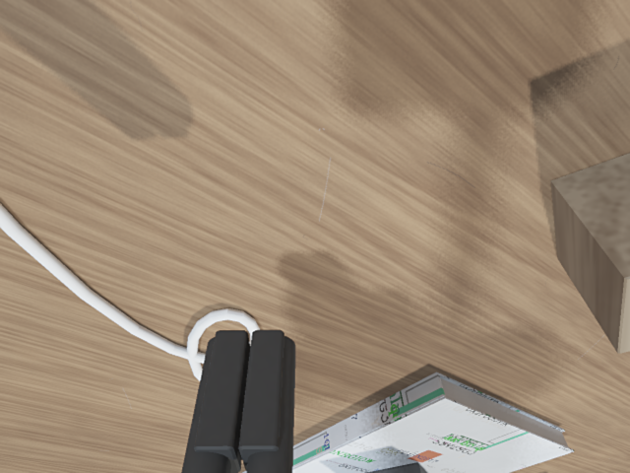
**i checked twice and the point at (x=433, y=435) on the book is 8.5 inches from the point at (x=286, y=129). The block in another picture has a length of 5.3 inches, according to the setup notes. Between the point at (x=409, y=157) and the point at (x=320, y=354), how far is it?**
Straight line: 4.7 inches.

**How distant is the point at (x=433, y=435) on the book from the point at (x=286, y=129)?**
That's given as 8.5 inches.

